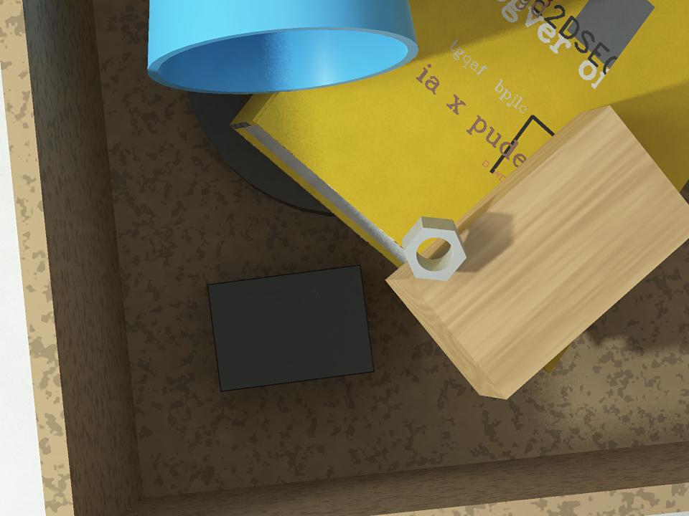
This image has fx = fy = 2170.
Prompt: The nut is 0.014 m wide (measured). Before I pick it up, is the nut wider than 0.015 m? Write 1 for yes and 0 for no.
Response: 0

